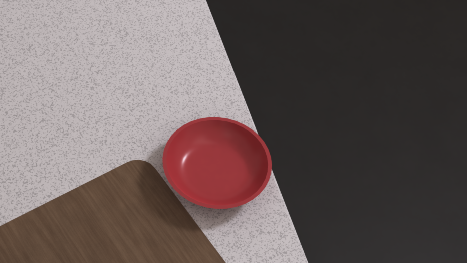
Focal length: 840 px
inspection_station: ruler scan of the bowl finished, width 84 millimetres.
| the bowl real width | 84 millimetres |
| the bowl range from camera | 663 millimetres |
